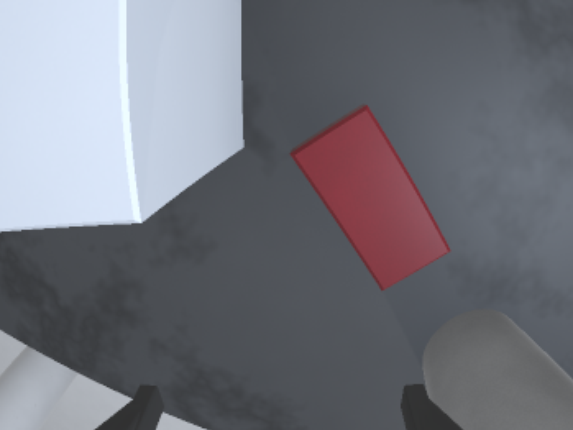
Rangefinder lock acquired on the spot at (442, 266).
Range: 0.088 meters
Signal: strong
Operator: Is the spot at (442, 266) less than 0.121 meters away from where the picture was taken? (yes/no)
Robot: yes
